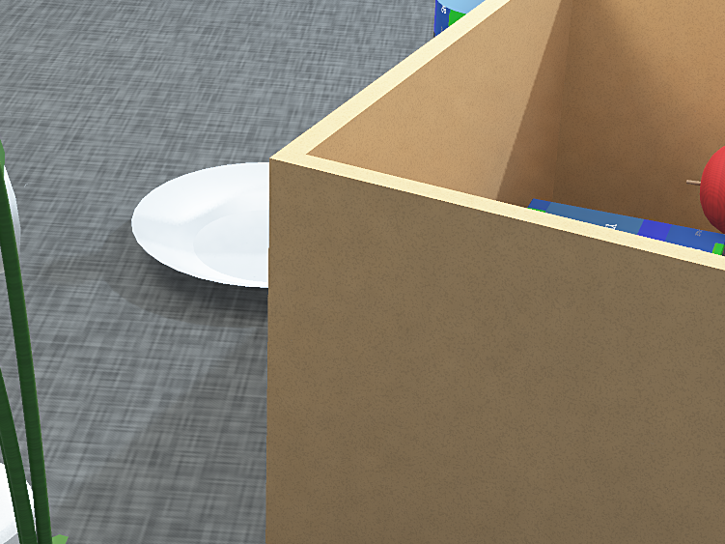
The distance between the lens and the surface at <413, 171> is 88.6 centimetres.
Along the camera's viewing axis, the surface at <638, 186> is 110.7 centimetres out.
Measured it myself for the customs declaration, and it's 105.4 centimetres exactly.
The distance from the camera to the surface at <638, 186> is 105.4 centimetres.
